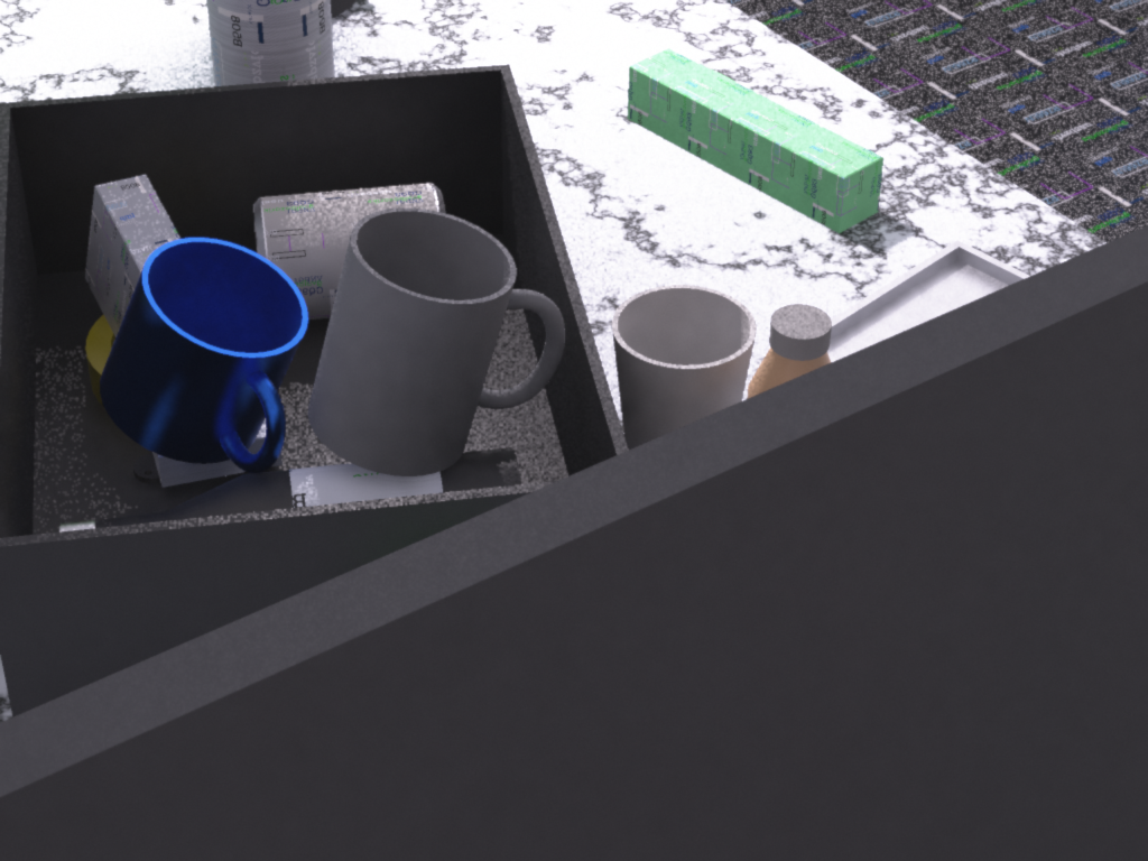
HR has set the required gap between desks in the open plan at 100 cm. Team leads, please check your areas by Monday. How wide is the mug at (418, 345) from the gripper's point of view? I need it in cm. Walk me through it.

Depth ~ 114.5 cm
Edge pixels: (330, 322), (552, 377)
Apparent span = sqrt((552 - 330)**2 + (377 - 322)**2) = 229 px
Focal length ~ 2290 px
True span = depth * apparent span / focal length = 114.5 * 229 / 2290 = 11.4 cm
